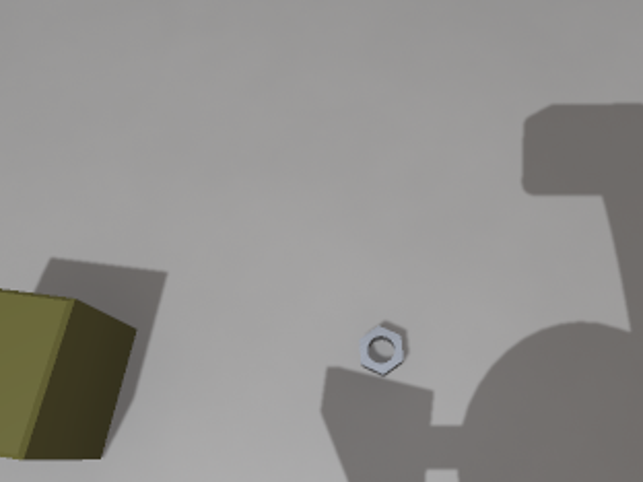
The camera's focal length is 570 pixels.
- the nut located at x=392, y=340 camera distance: 8.4 inches
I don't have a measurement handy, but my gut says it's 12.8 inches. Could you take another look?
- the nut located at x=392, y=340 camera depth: 8.4 inches
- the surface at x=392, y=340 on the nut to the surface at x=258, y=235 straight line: 2.9 inches
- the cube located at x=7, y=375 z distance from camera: 7.3 inches
